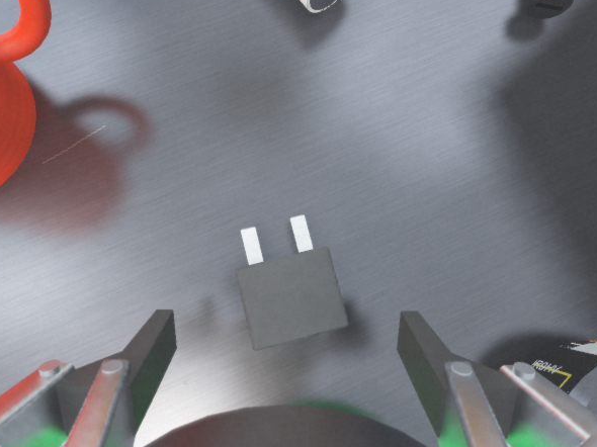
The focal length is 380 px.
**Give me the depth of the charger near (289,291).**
157 mm

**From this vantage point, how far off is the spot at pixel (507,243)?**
182 mm

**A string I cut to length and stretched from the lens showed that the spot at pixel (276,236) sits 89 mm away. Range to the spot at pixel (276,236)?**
89 mm

